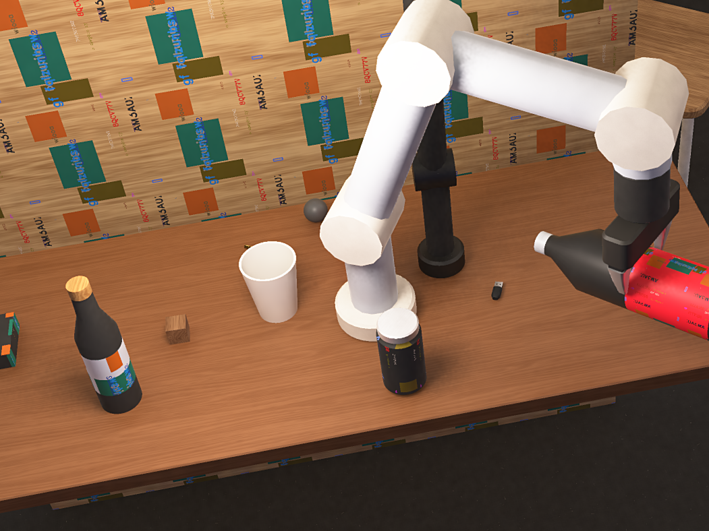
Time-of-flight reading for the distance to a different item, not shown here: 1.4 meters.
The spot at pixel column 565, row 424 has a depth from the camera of 2.73 meters.
